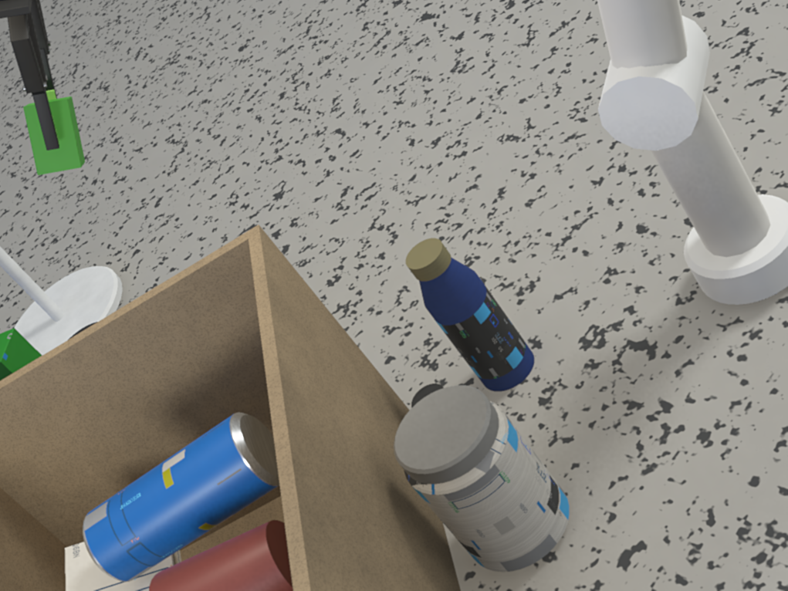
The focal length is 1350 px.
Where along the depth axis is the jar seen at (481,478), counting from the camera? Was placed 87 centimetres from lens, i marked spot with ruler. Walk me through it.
Distance ≈ 87.0 cm (your figure)
There's nothing to calculate: the depth is 87.0 cm.
